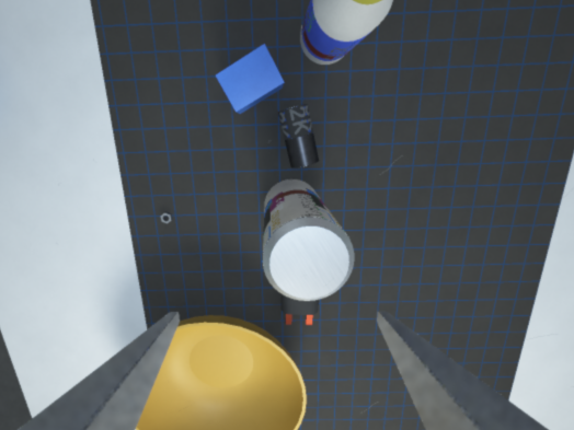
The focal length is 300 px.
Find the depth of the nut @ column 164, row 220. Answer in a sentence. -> The nut @ column 164, row 220 sits 0.292 meters from the camera.
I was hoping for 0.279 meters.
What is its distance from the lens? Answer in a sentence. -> Seen from the camera, the nut @ column 164, row 220 lies at a depth of 0.292 meters.
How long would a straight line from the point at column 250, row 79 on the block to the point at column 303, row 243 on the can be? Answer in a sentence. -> Measured in 3D, the distance from the point at column 250, row 79 on the block to the point at column 303, row 243 on the can is 0.139 meters.
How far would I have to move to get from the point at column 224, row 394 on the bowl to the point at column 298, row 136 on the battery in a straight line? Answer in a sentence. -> The direct distance between the point at column 224, row 394 on the bowl and the point at column 298, row 136 on the battery works out to 0.312 meters.
